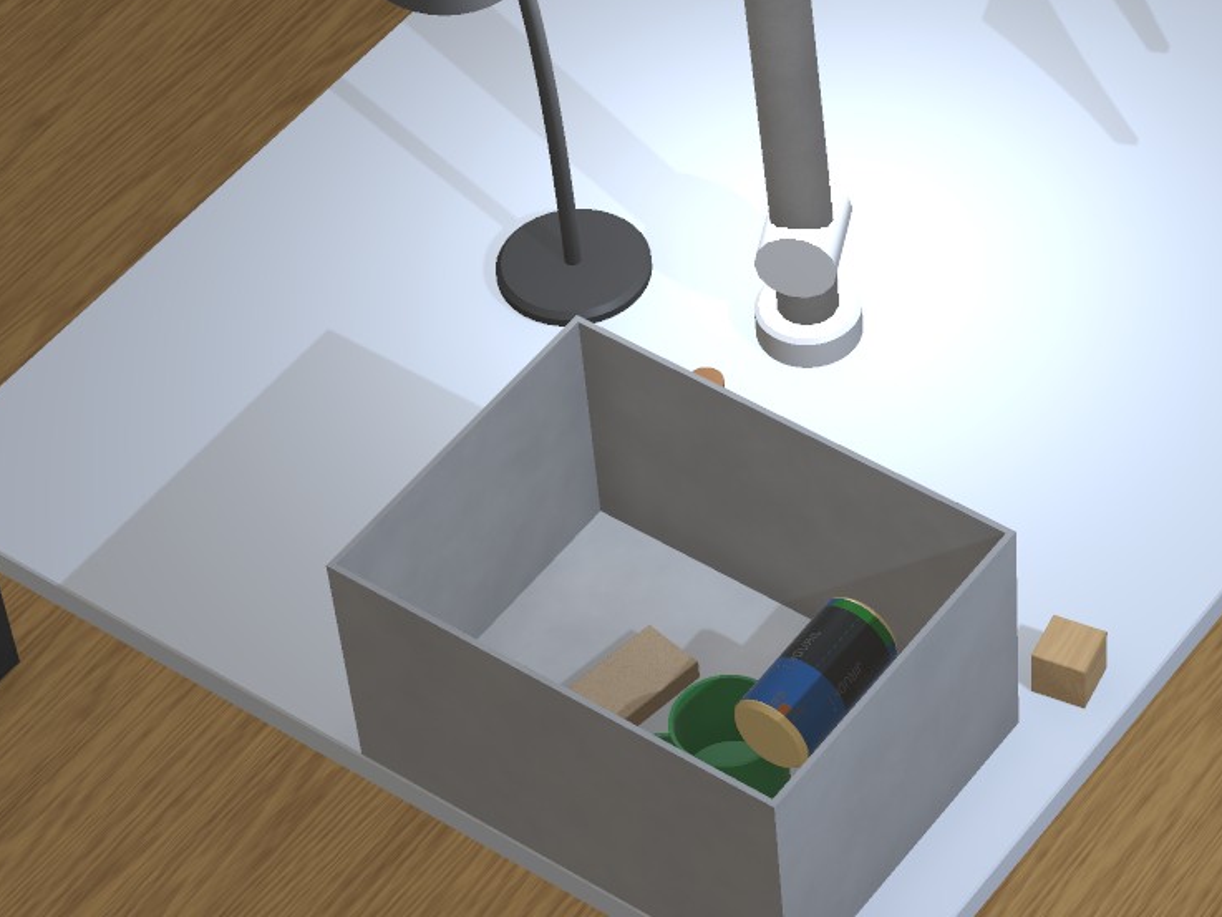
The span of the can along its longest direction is 0.13 m.
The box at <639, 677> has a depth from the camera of 3.35 m.
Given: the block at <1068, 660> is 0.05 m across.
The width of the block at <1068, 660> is 0.05 m.
